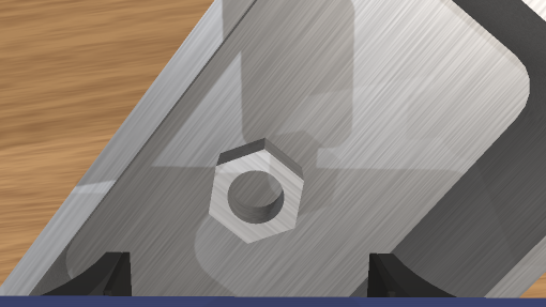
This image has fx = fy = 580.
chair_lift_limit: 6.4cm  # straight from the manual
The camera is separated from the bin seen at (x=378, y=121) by 22.1cm.
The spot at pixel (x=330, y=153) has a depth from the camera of 22.5cm.
